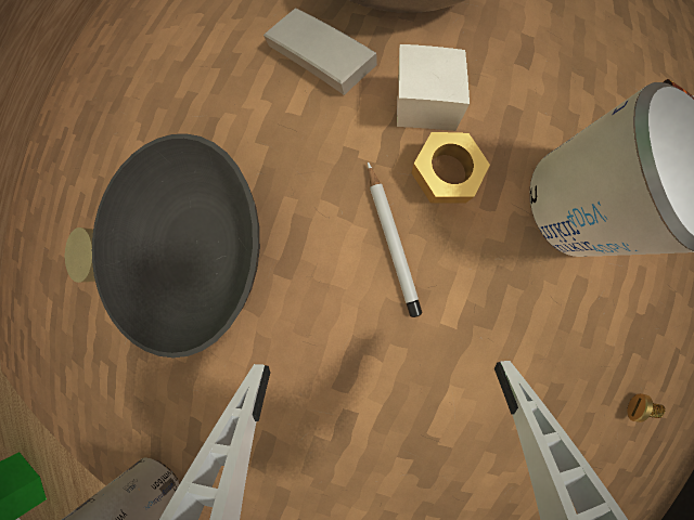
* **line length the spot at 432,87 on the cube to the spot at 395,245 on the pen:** 92 mm
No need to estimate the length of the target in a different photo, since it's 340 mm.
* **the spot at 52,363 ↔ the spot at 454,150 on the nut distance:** 430 mm
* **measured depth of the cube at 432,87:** 150 mm
